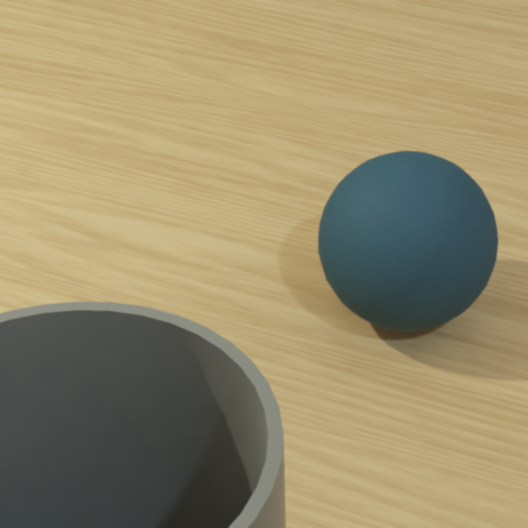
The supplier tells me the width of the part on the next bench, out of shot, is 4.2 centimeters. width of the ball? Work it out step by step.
Depth: about 43.4 cm
Edges: (318, 241), (497, 241)
Apparent size = 497 - 318 = 179 px
Focal length: about 1380 px
Physical size = depth * apparent size / focal length = 43.4 * 179 / 1380 = 5.6 cm
